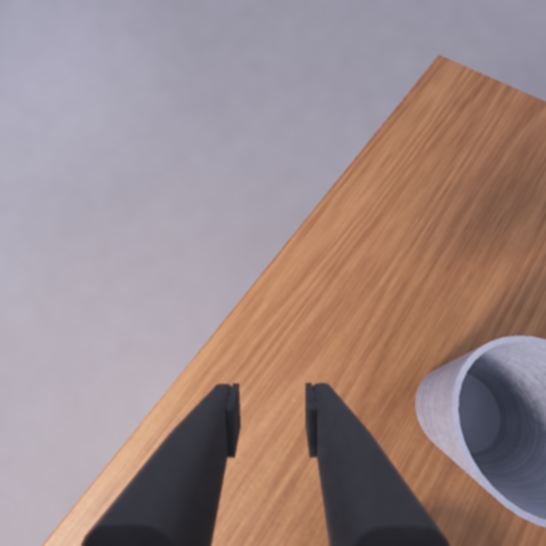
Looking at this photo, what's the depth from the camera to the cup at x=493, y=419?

Maybe 21.6 cm.

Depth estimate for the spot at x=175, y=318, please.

About 87.3 cm from the camera.

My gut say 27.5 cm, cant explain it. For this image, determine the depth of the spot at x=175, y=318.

It's about 87.3 cm away.

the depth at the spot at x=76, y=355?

About 84.7 cm.

